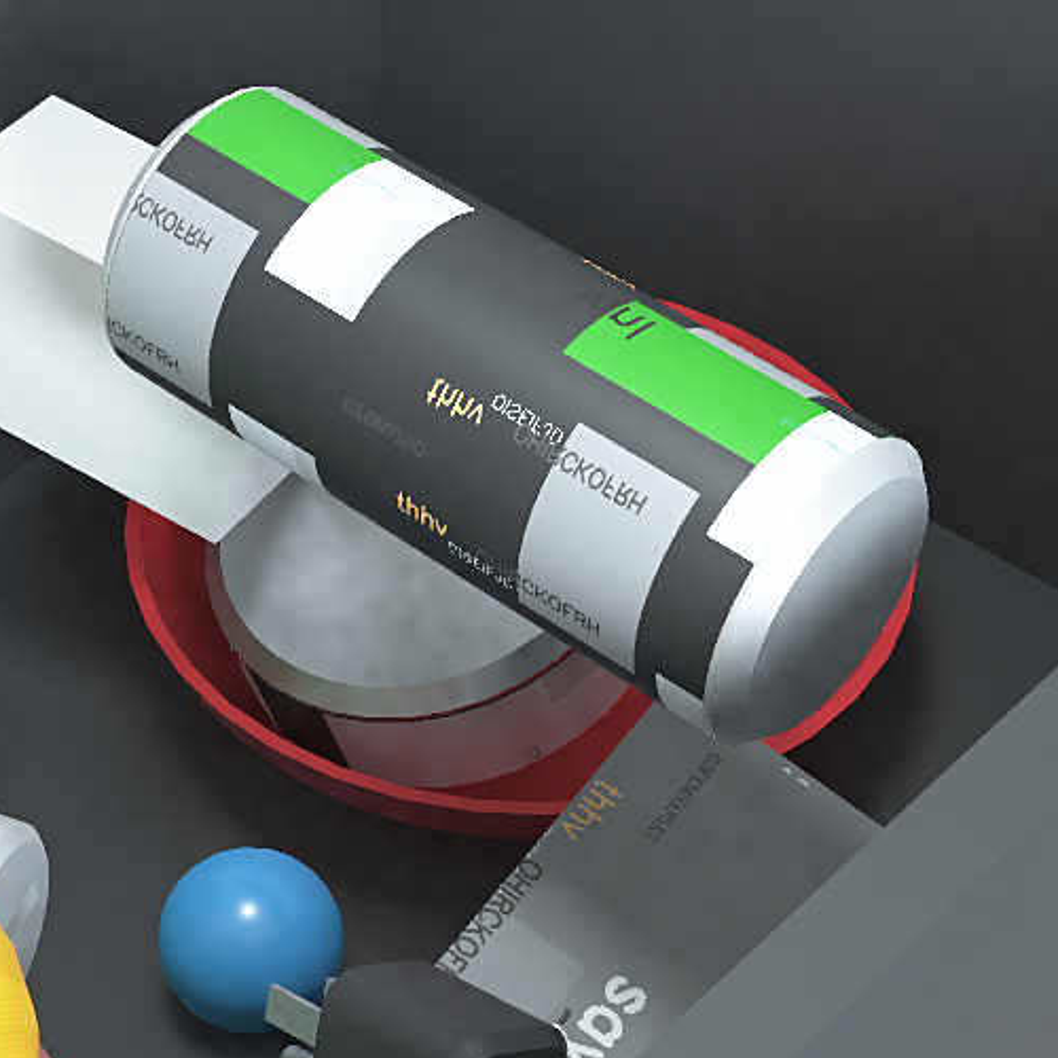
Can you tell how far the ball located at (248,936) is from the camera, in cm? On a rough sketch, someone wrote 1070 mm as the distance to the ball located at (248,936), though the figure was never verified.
The distance between the lens and the ball located at (248,936) is 60.2cm.
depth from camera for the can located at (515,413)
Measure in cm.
Along the camera's viewing axis, the can located at (515,413) is 51.3cm out.
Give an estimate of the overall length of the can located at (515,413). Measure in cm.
The overall length of the can located at (515,413) works out to 14cm.
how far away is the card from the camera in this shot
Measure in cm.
The card has a depth from the camera of 59.5cm.
